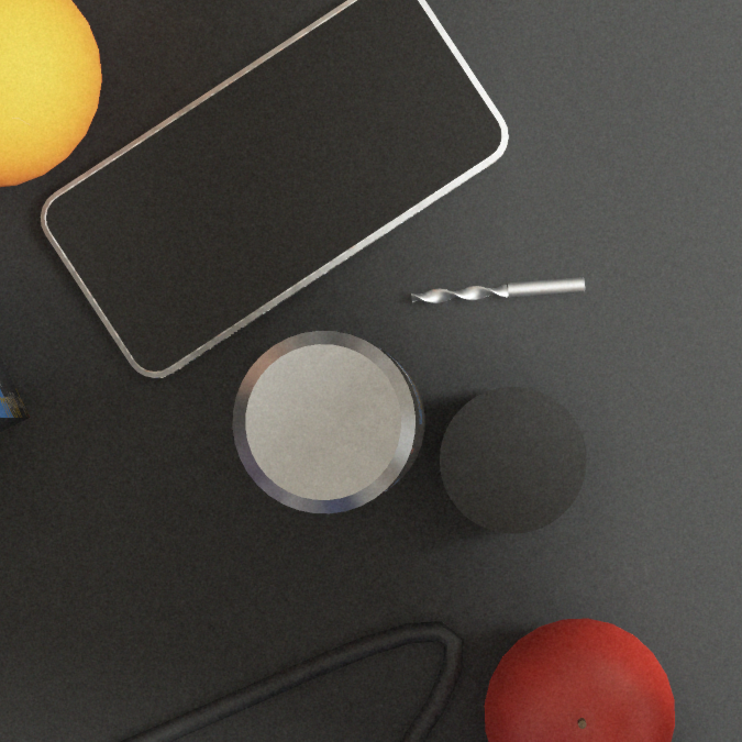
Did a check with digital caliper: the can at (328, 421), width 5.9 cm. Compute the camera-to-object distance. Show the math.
Physical size ≈ 5.9 cm (from the question)
Edge pixels: (245, 374), (407, 471)
Size in the image = √((407 − 245)² + (471 − 374)²) = 189 px
Focal length ≈ 3500 px
Distance = focal length × physical size ÷ size in the image = 3500 × 5.9 ÷ 189 = 109.3 cm
